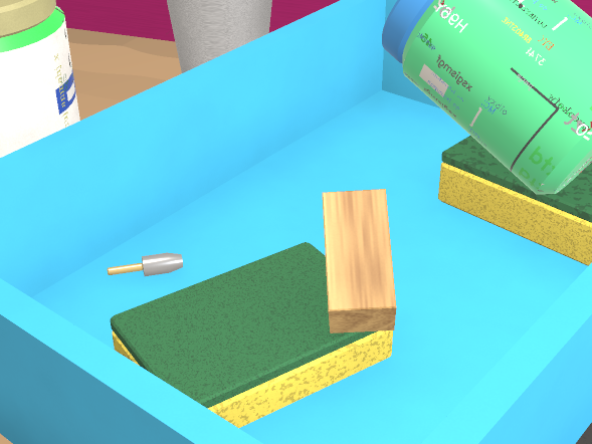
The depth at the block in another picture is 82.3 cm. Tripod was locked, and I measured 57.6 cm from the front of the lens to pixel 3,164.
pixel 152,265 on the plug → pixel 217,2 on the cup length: 27.1 cm.
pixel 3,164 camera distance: 57.6 cm.
